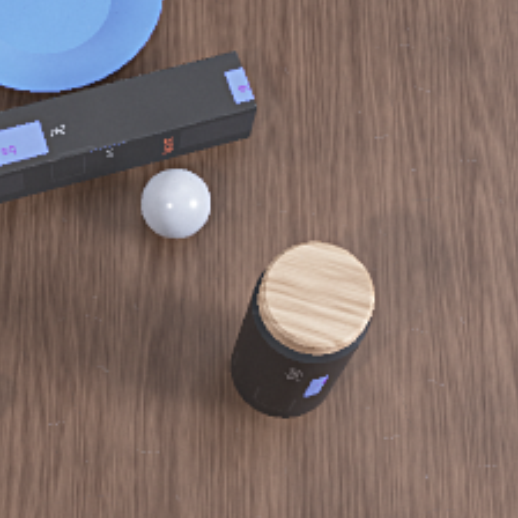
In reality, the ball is 0.04 meters wide.
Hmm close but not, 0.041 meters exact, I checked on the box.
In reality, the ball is 0.041 meters wide.
